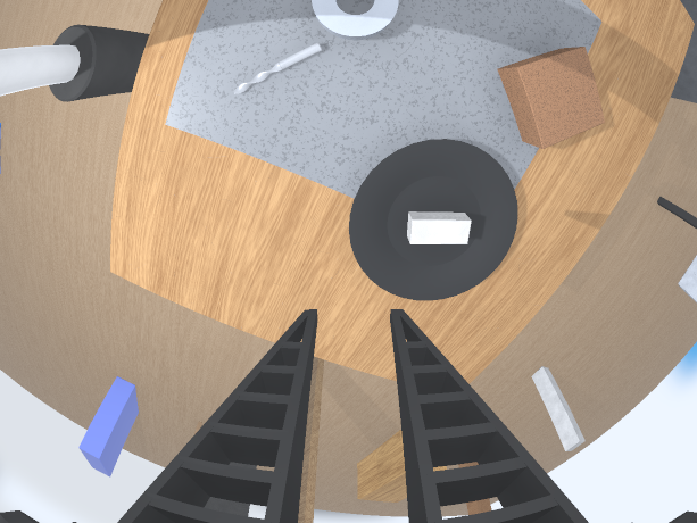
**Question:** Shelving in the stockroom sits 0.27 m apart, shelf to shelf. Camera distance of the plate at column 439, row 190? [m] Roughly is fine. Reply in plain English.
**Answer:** Along the camera's viewing axis, the plate at column 439, row 190 is 0.3 m out.

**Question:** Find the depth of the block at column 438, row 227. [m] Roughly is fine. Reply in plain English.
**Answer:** The z-distance from the camera to the block at column 438, row 227 is 0.29 m.

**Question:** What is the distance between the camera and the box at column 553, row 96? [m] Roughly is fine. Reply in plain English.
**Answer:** The box at column 553, row 96 has a depth from the camera of 0.21 m.

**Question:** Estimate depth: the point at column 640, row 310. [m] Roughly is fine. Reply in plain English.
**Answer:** The point at column 640, row 310 is at a depth of 1.63 m.

